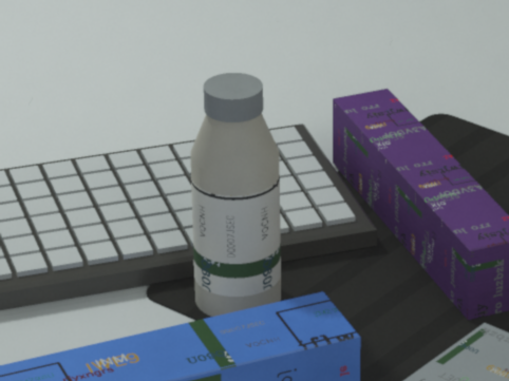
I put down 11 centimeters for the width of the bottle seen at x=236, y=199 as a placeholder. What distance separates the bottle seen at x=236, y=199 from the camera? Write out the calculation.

Physical span ~ 4.5 cm
Edges: (191, 195), (279, 192)
Apparent span = sqrt((279 - 191)**2 + (195 - 192)**2) = 88 px
Focal length ~ 2390 px
Distance = focal length * physical span / apparent span = 2390 * 4.5 / 88 = 122.2 cm
